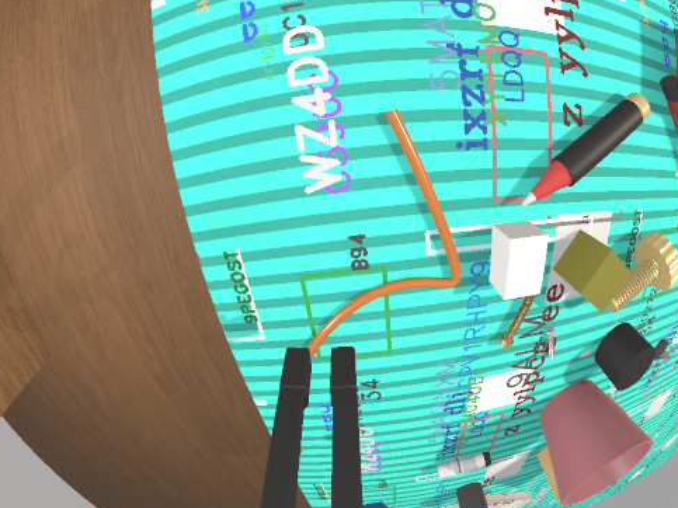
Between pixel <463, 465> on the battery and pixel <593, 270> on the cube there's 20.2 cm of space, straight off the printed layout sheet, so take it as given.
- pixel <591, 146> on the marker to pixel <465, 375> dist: 15.4 cm.
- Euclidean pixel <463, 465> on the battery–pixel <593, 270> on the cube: 20.2 cm.
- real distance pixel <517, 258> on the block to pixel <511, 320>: 5.8 cm.
